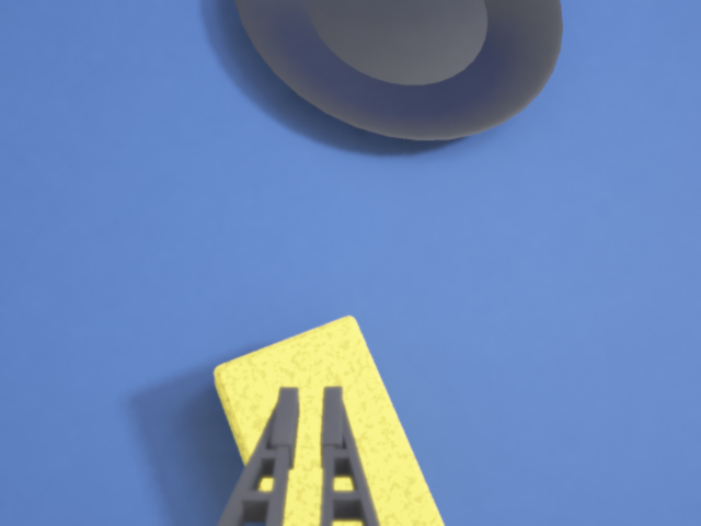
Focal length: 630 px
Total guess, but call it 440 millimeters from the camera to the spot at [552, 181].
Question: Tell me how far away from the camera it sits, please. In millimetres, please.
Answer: 343 millimeters

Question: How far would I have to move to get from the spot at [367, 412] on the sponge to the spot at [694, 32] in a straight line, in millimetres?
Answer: 330 millimeters

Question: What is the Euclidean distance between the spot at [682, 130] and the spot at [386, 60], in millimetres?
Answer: 181 millimeters

